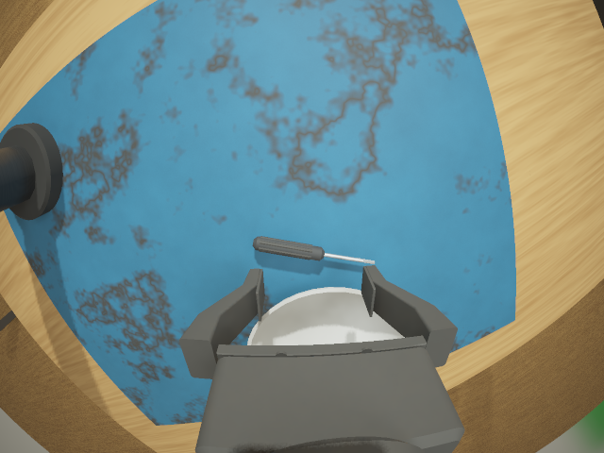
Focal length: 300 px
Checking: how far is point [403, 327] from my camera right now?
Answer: 0.145 m
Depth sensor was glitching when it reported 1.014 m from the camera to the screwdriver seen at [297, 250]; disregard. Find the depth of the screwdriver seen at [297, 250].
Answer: 0.222 m
